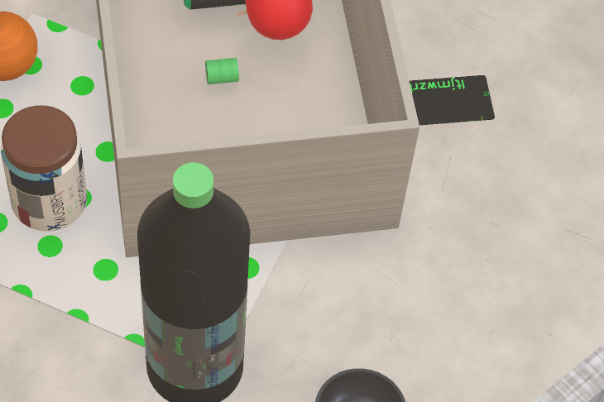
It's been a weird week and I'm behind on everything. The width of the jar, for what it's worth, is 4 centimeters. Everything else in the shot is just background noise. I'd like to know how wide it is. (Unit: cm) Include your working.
Real size = 4.0 cm (your figure)
There's nothing to calculate: the width is 4.0 cm.
